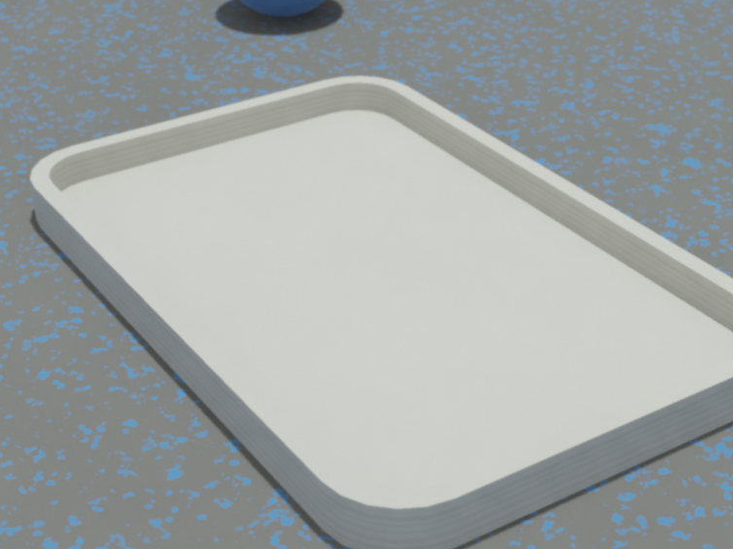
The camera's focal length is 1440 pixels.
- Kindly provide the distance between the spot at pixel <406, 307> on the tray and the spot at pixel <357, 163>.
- 7.4 centimeters
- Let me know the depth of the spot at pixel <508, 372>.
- 30 centimeters
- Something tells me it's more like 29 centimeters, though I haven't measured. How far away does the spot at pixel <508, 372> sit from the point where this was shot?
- 30 centimeters
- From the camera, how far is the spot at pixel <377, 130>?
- 40.3 centimeters
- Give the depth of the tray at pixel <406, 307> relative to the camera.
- 32.2 centimeters
